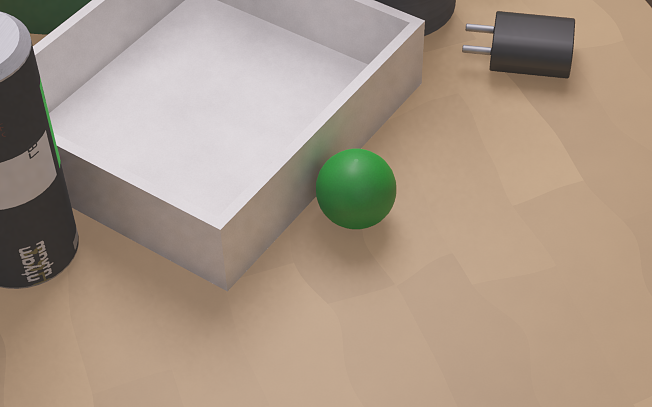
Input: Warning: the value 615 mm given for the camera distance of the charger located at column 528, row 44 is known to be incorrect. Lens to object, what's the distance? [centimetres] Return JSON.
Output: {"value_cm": 68.9}
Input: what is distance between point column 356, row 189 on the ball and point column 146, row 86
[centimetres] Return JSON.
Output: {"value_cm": 16.2}
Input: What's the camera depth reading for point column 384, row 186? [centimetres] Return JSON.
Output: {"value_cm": 60.5}
